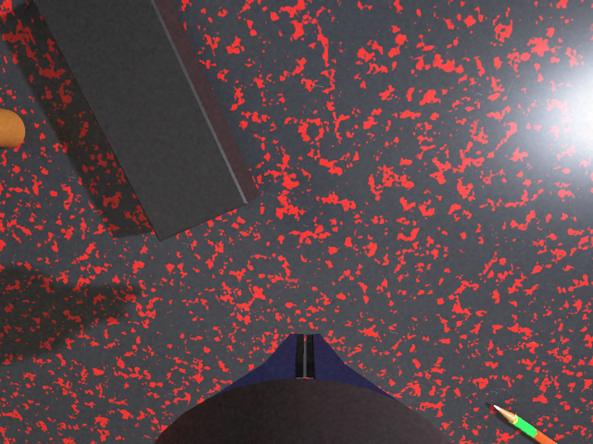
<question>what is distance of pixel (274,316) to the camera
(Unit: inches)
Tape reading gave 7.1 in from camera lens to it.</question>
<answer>According to the information above, 7.1 in.</answer>
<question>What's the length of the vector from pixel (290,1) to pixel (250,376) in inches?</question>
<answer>Straight line: 6.4 in.</answer>
